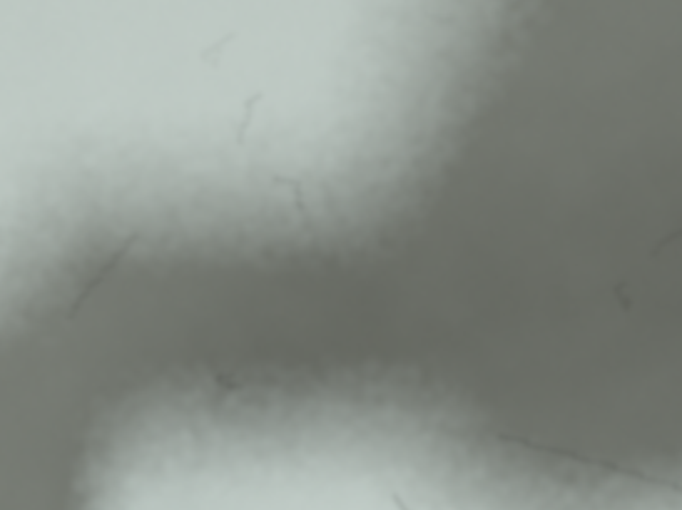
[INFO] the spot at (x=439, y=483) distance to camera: 0.115m
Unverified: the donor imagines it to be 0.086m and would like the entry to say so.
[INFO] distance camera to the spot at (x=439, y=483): 0.115m
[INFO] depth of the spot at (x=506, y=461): 0.115m
